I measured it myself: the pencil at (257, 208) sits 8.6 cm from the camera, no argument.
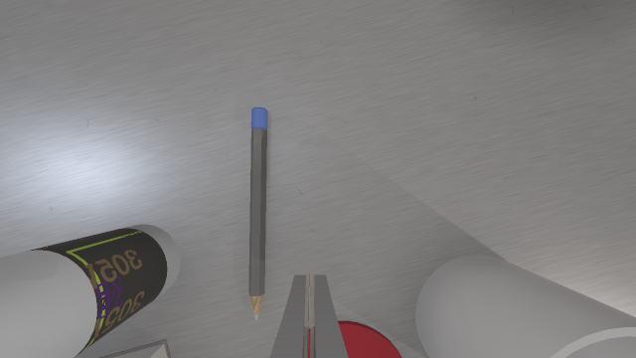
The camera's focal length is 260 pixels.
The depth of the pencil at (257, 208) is 8.6 cm.
